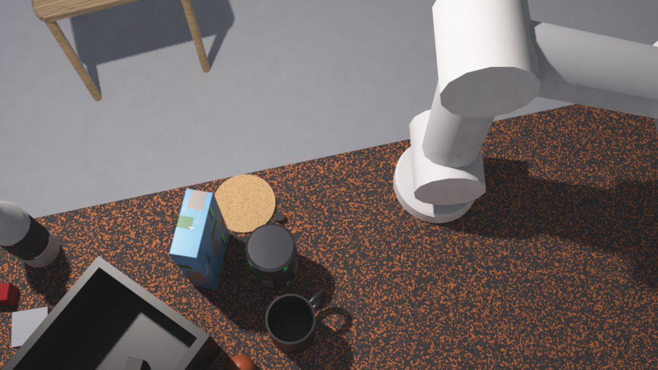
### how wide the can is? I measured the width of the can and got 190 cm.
I think there's been a mix-up: it looks like 7 cm, not 190 cm.

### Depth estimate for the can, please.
90.9 cm.

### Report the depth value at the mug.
97.8 cm.

